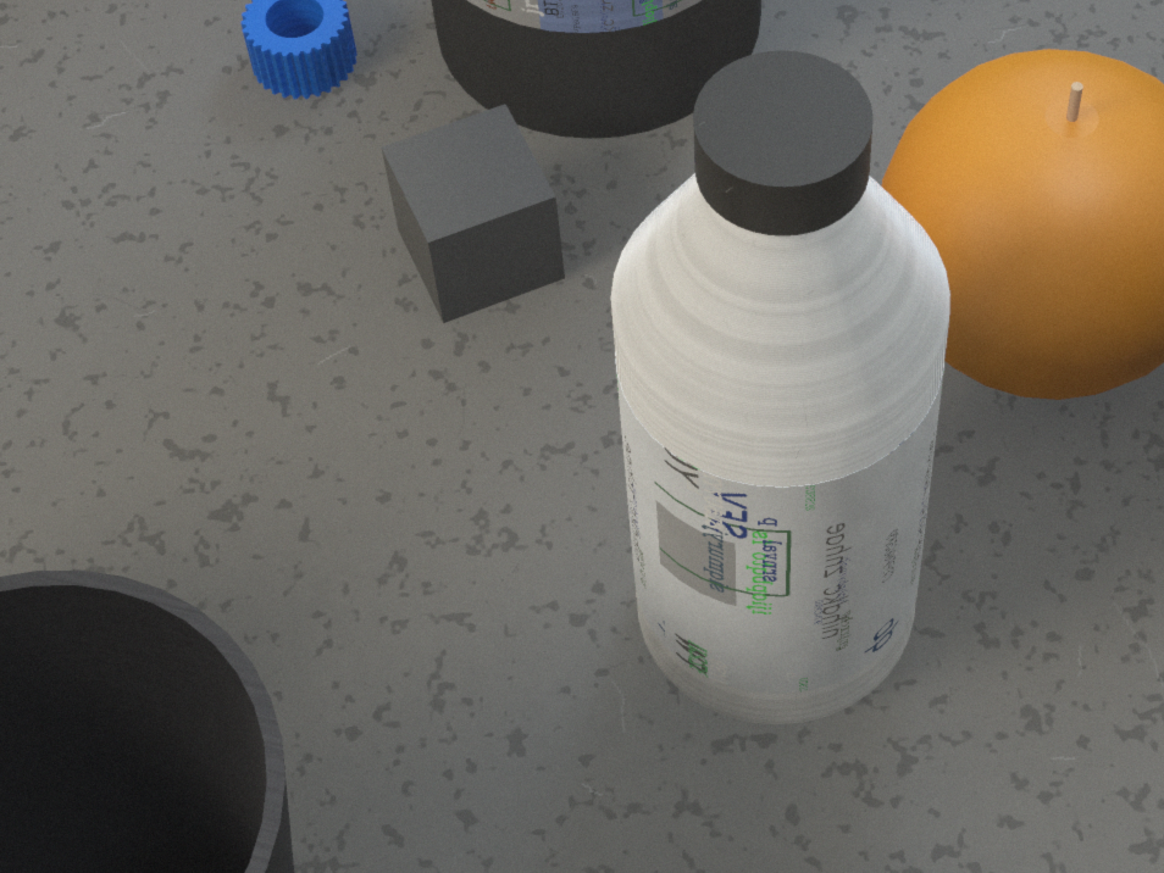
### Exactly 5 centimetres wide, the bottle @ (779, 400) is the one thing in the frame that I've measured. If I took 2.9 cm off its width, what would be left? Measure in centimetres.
2.1

